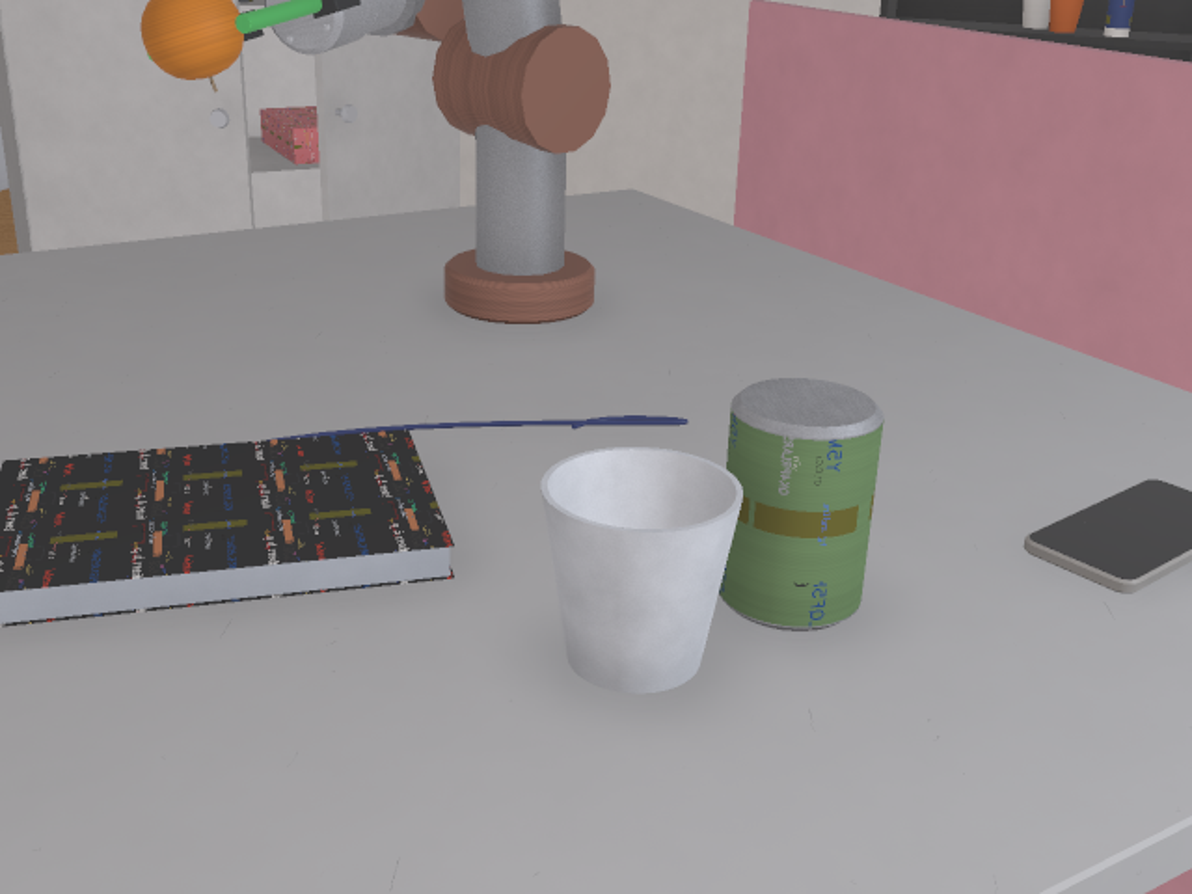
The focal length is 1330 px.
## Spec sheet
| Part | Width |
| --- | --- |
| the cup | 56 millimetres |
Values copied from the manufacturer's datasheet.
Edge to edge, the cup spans 56 millimetres.
